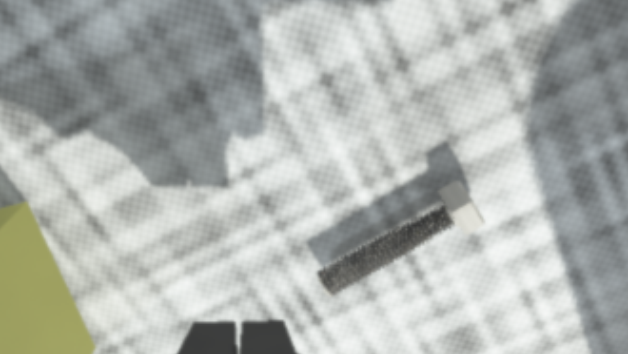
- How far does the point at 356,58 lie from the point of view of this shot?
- 13.3 centimetres
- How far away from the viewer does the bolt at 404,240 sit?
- 14.2 centimetres
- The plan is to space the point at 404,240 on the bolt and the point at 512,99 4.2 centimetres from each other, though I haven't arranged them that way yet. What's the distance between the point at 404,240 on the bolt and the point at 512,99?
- 4.3 centimetres
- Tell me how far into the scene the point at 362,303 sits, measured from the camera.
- 15.9 centimetres
